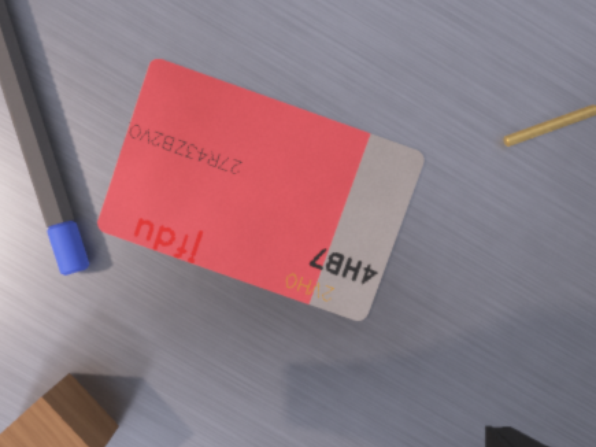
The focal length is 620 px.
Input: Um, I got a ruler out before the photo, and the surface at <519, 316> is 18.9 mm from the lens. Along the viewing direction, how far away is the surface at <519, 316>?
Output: About 18.9 centimeters, going by the photo. Is 18.9 mm a typo?
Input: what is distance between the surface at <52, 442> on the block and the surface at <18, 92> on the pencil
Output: approx. 9.8 centimeters
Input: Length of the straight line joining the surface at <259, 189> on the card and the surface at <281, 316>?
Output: approx. 3.9 centimeters
